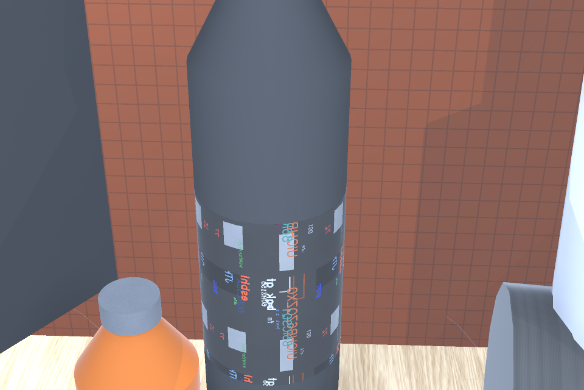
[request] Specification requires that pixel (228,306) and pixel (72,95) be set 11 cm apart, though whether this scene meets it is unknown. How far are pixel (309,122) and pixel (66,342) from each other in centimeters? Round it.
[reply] 28 cm
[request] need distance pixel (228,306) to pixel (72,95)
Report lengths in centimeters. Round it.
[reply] 15 cm
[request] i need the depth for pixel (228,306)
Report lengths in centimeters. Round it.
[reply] 51 cm
